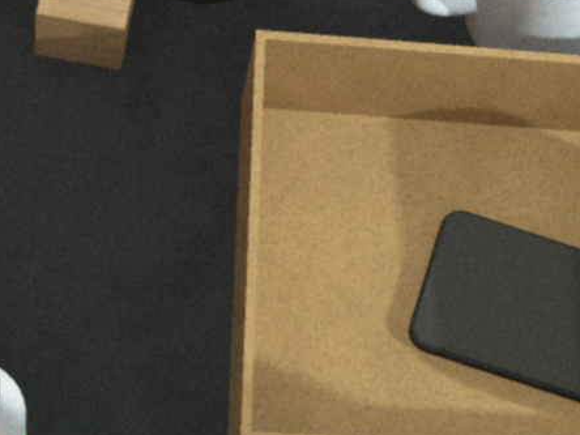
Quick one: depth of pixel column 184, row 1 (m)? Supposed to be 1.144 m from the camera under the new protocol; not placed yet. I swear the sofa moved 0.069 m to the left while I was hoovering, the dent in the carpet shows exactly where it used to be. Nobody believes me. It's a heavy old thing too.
1.2
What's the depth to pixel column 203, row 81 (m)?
1.183
